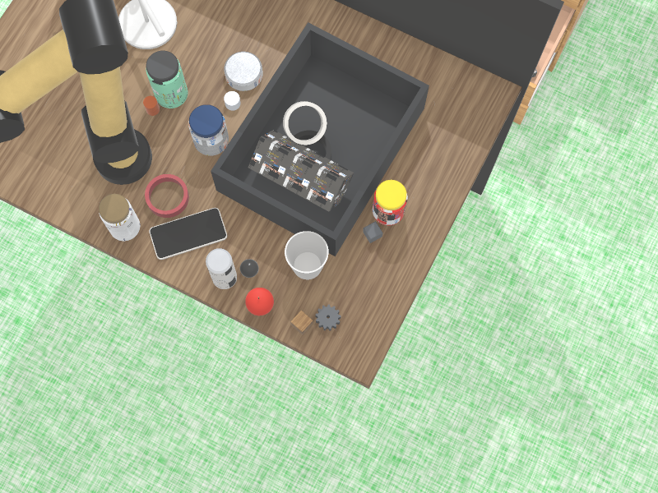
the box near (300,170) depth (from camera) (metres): 2.2
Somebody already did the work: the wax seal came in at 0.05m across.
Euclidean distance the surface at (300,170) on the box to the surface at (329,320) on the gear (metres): 0.32
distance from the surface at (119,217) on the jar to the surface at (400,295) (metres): 0.61
